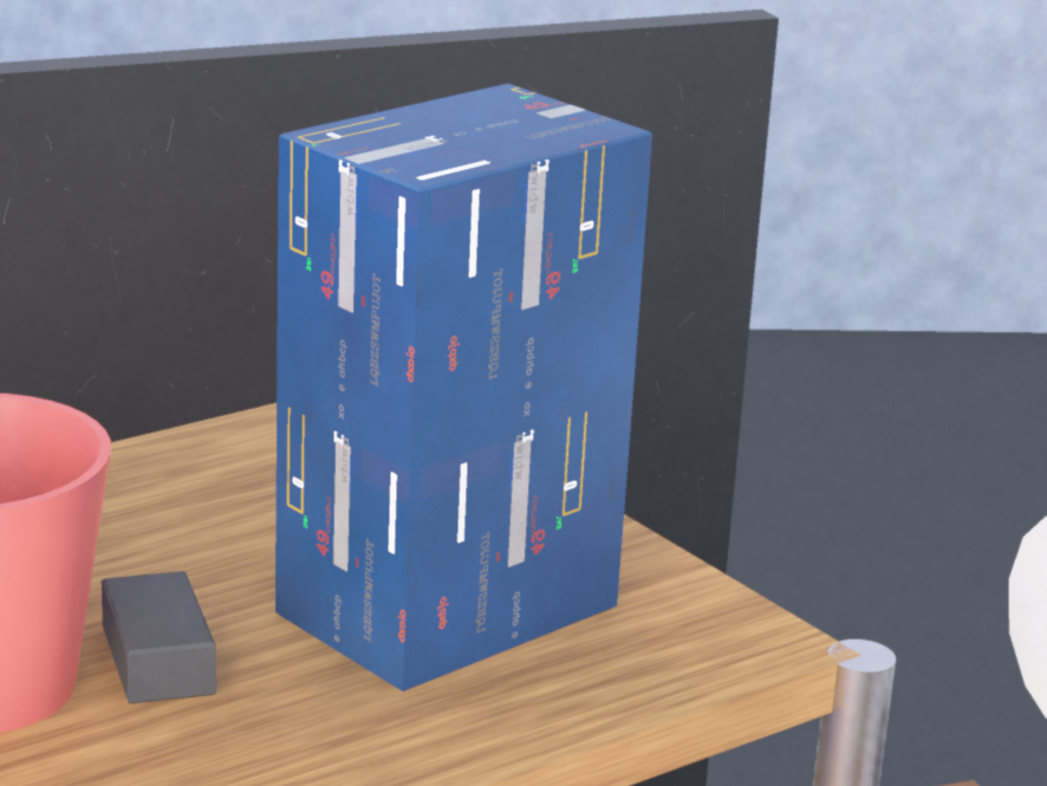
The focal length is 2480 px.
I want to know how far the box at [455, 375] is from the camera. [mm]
718 millimeters.
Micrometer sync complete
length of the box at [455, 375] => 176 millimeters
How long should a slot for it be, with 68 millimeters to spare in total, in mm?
244 millimeters.
